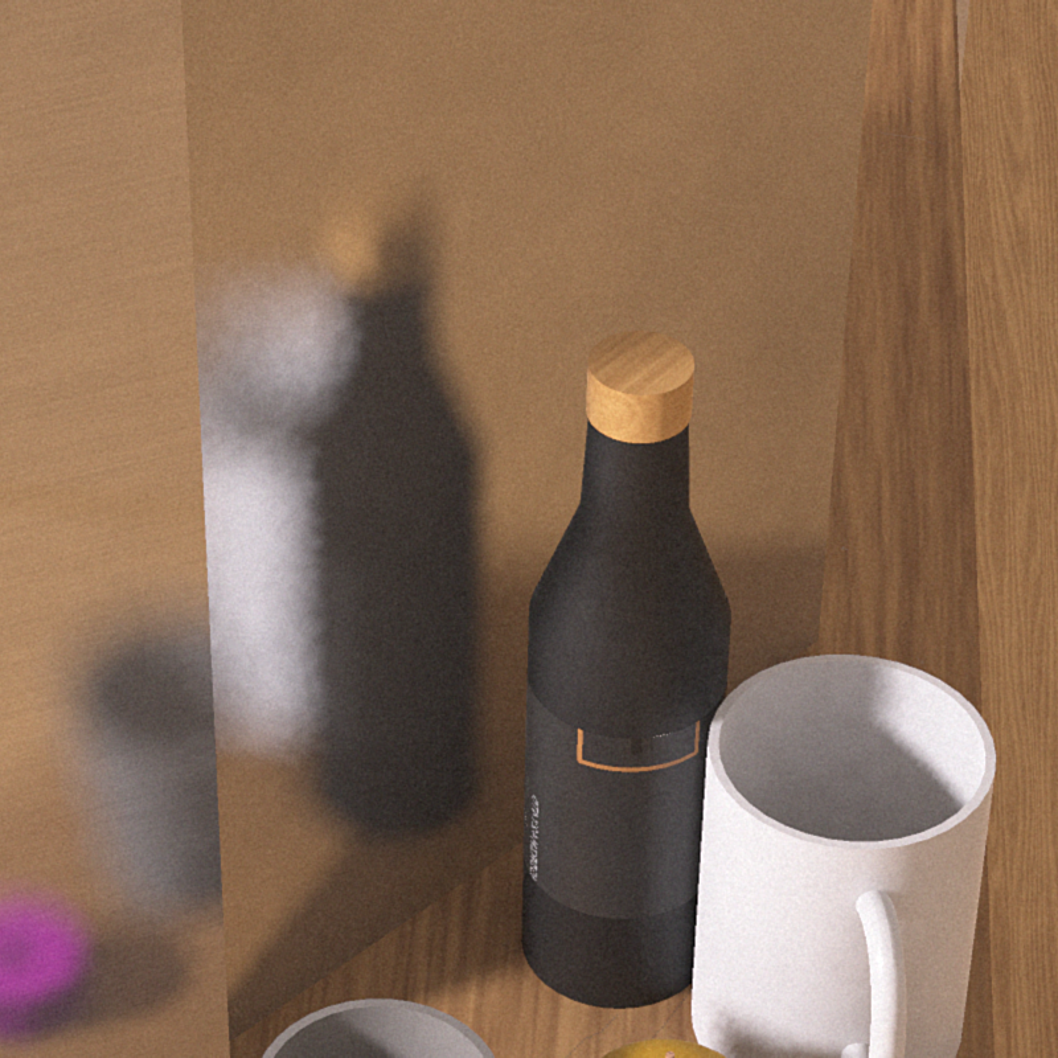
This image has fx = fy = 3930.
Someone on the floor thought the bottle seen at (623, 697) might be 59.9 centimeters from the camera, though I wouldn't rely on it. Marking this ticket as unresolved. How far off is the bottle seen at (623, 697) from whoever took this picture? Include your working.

Physical size ≈ 5.8 cm
Opposite edges: (528, 665), (726, 674)
Size in pixels = sqrt((726 - 528)^2 + (674 - 665)^2) = 198 px
Distance from the camera = focal length * physical size / size in pixels = 3930 * 5.8 / 198 = 115.1 cm
